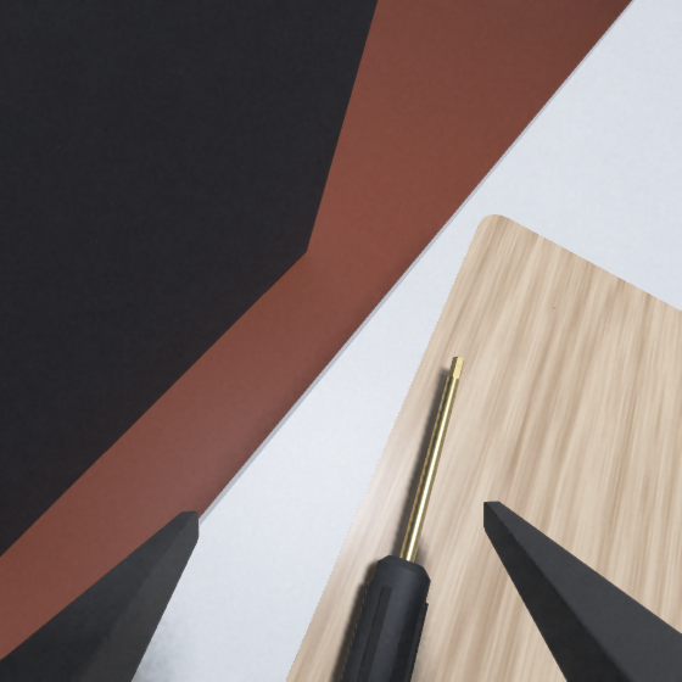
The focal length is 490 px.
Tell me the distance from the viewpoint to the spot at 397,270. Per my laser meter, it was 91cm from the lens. 91cm
